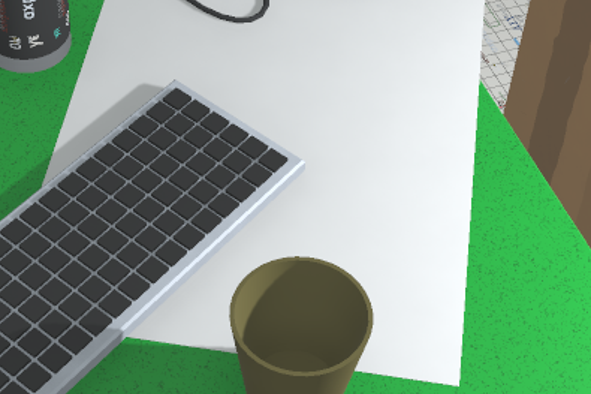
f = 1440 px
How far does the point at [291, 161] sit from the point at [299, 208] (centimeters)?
3.8 cm.
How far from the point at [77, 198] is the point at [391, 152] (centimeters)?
24.3 cm.
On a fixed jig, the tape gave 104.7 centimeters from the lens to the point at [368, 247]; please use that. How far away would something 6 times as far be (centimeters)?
628.2 cm.
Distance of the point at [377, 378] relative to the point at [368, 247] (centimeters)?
10.9 cm.
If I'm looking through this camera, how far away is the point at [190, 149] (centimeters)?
107.5 cm.
